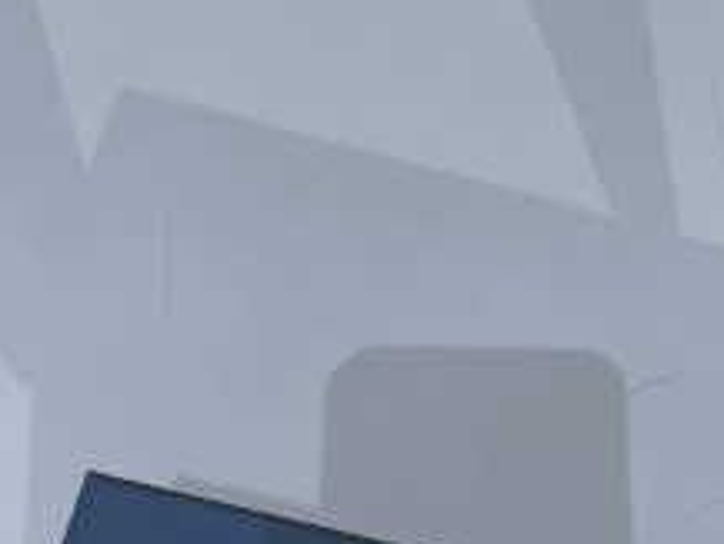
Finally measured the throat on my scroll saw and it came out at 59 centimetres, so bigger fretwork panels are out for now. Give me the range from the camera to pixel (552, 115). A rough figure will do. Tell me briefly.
Estimated at 22 centimetres.
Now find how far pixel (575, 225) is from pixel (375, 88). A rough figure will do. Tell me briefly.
Estimated: 3 centimetres.
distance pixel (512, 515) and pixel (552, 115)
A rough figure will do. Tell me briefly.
approx 6 centimetres
